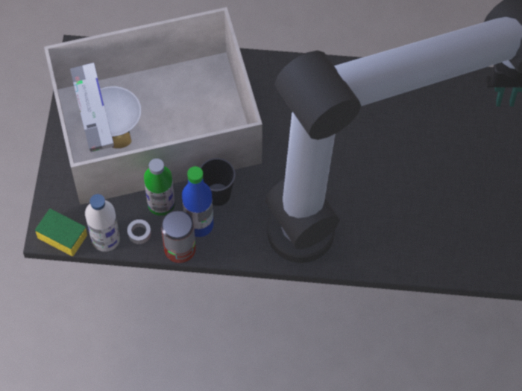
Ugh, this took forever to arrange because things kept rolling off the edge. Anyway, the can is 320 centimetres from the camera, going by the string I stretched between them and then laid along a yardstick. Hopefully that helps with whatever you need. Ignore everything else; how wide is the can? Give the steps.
Depth = 320.0 cm, as given
Edges: (163, 238), (194, 235)
Span in the image = sqrt((194 - 163)^2 + (238 - 235)^2) = 31 px
Focal length: about 1420 px
True span = depth * span in the image / focal length = 320.0 * 31 / 1420 = 7.0 cm
